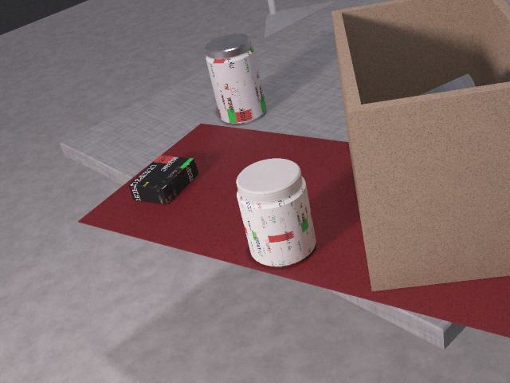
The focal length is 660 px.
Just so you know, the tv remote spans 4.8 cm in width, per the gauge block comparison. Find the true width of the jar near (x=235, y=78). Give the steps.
Depth ≈ 110.7 cm
Endpoints: (212, 85), (259, 73)
Apparent size = √((259 - 212)² + (85 - 73)²) = 49 px
True size = depth · apparent size / focal length = 110.7 · 49 / 660 = 8.2 cm
